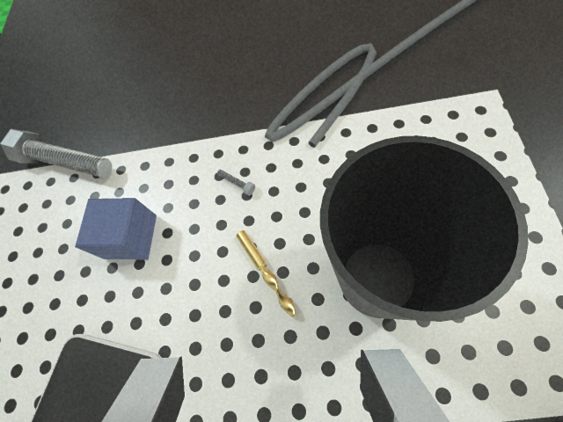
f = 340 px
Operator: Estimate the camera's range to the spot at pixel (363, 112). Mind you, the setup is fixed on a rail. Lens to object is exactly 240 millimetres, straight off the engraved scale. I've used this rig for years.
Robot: 240 millimetres.
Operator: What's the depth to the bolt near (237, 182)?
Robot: 224 millimetres.
